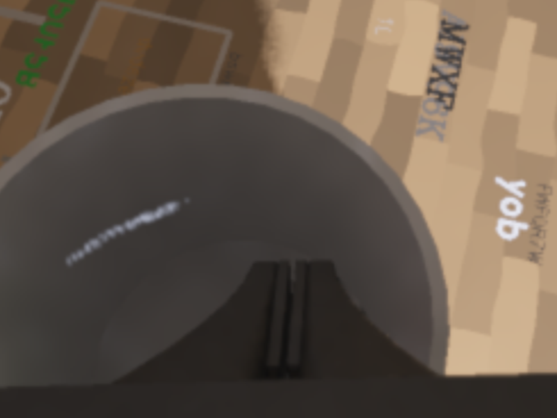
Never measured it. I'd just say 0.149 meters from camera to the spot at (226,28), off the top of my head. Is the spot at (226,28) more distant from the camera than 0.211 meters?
Yes
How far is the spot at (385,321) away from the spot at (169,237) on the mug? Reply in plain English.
The distance is about 0.067 meters.
